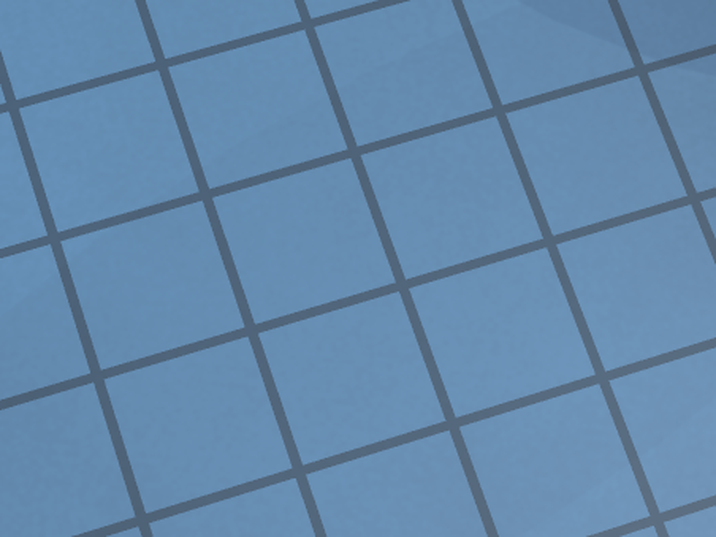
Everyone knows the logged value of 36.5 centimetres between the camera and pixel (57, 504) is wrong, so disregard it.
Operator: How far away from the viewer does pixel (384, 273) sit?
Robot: roughly 29.6 centimetres
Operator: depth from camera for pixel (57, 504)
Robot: roughly 28.7 centimetres
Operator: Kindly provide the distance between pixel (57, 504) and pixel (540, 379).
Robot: roughly 4.5 centimetres
